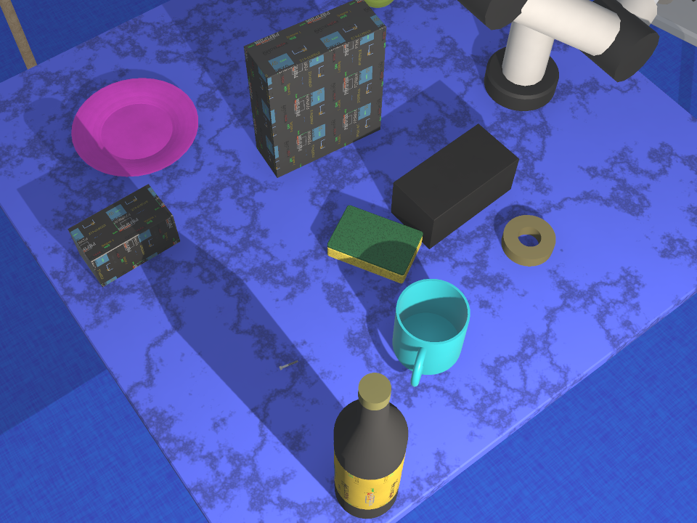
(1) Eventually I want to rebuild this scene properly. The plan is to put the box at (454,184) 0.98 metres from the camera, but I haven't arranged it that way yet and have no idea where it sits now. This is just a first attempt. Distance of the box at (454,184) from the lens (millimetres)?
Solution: 1210 millimetres
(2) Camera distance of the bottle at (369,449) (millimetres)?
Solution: 878 millimetres
